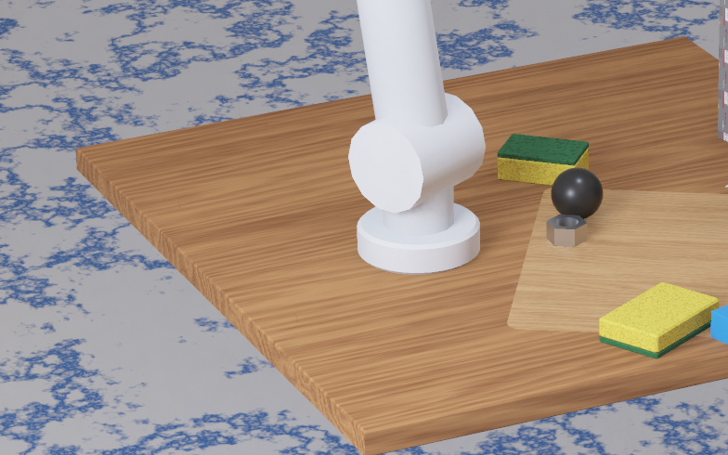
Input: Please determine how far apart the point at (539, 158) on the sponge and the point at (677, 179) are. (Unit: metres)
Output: ~0.16 meters
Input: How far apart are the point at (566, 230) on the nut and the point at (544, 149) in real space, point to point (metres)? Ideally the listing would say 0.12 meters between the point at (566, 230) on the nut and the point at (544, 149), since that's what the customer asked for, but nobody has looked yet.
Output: ~0.19 meters
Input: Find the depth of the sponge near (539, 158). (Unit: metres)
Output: ~4.8 meters
